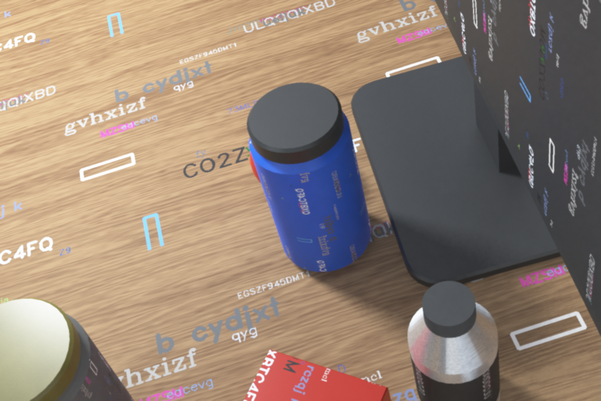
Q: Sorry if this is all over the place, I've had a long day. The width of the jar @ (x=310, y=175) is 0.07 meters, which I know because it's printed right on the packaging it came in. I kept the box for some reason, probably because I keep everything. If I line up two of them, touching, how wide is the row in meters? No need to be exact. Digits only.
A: 0.14
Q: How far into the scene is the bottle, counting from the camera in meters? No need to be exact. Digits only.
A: 0.54
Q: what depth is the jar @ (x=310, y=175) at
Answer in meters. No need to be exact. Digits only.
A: 0.62
